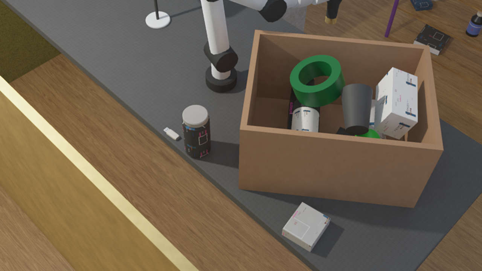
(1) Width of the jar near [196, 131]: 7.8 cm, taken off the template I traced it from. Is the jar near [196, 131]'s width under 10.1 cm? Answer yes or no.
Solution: yes
